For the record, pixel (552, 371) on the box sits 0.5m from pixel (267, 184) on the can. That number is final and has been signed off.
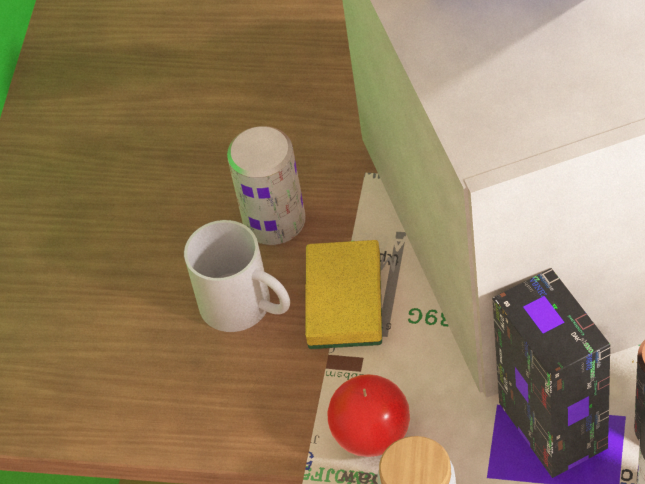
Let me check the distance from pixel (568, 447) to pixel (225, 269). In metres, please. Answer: 0.5m
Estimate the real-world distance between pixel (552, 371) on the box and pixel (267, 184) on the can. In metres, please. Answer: I'll go with the given 0.5m.
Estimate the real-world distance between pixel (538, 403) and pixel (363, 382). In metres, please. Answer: Straight line: 0.2m.
